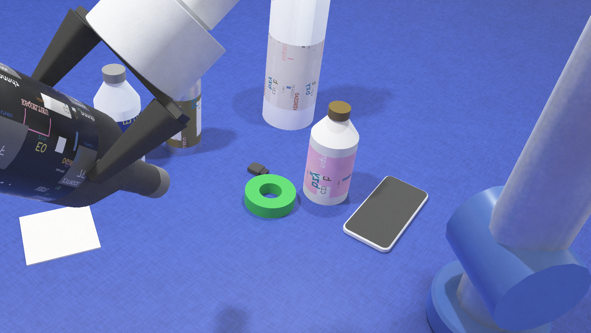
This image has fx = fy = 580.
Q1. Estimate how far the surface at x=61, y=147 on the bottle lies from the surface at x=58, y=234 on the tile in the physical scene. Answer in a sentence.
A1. Between the surface at x=58, y=234 on the tile and the surface at x=61, y=147 on the bottle, the distance is 41.4 centimetres.

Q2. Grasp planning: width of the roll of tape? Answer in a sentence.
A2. Measured across, the roll of tape comes to 7 centimetres.

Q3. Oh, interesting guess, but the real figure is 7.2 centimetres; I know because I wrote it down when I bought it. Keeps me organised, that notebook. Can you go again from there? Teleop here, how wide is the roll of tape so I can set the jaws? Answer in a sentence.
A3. The roll of tape measures 7.2 centimetres across.

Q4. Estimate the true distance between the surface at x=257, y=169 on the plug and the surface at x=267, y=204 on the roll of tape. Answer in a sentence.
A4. A straight line from the surface at x=257, y=169 on the plug to the surface at x=267, y=204 on the roll of tape would be 9.1 centimetres long.

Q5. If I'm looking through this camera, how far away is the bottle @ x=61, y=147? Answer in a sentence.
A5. Relative to the camera, the bottle @ x=61, y=147 sits at a depth of 36.9 centimetres.

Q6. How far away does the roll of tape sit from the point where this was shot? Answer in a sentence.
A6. The z-distance from the camera to the roll of tape is 80.8 centimetres.

